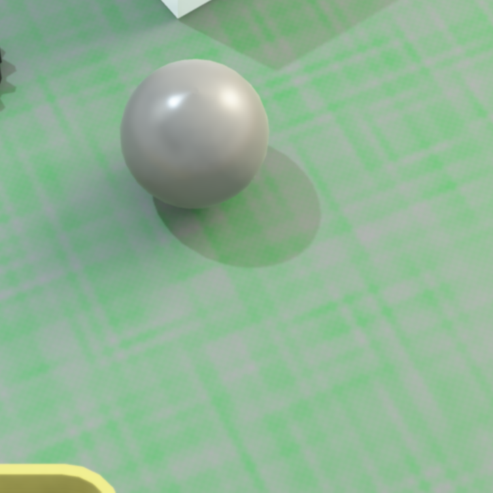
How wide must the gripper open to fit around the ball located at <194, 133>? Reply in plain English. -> About 4.2 cm.
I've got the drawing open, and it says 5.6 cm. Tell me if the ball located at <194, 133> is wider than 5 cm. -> yes
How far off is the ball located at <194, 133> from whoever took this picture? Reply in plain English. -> 59.2 cm.
